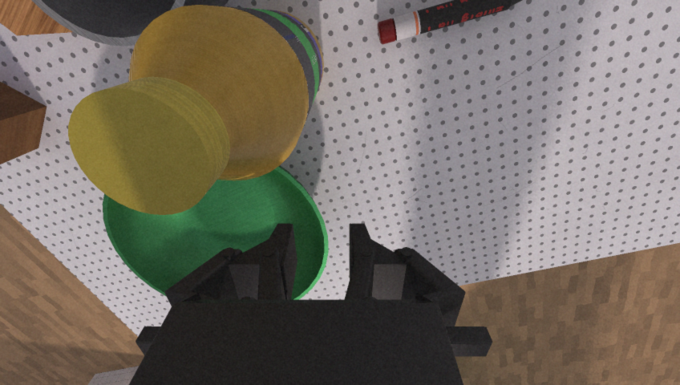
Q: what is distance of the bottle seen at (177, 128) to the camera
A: Approx. 6.3 cm
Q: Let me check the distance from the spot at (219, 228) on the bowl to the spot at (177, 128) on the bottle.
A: Approx. 21.6 cm
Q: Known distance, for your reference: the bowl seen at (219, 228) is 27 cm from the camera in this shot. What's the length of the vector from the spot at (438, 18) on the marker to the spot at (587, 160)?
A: Approx. 16.5 cm
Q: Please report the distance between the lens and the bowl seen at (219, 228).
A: 27 cm
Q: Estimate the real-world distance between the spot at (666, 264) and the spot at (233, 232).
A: Approx. 162.5 cm
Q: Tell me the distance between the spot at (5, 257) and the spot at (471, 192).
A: Approx. 175.1 cm
